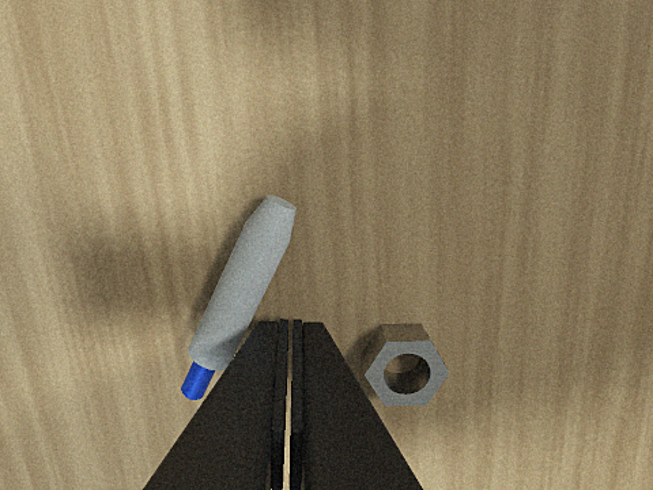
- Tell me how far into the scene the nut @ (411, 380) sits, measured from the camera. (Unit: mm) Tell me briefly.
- 114 mm from the camera.
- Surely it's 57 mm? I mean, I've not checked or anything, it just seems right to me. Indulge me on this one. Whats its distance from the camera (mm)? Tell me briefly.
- 114 mm, roughly.
